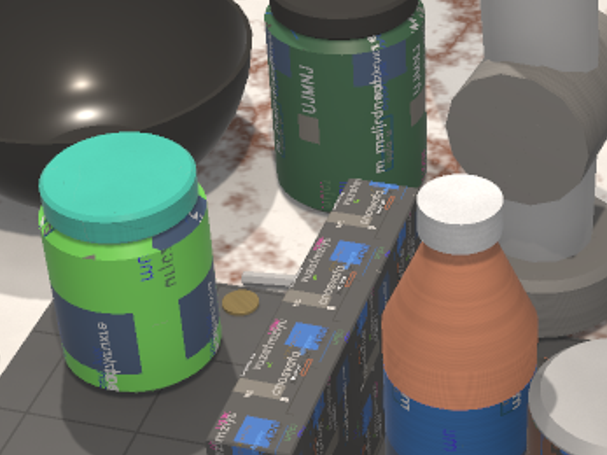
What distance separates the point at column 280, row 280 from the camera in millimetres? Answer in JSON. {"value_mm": 820}
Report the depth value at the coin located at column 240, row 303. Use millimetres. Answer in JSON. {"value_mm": 812}
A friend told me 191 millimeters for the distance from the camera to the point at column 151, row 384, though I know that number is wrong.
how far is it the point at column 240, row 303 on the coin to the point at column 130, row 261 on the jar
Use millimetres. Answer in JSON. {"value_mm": 109}
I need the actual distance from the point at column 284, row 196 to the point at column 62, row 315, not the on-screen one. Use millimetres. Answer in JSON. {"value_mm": 178}
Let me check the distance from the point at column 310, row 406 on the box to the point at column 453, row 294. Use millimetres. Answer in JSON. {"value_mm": 81}
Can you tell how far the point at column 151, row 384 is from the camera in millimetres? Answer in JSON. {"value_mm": 757}
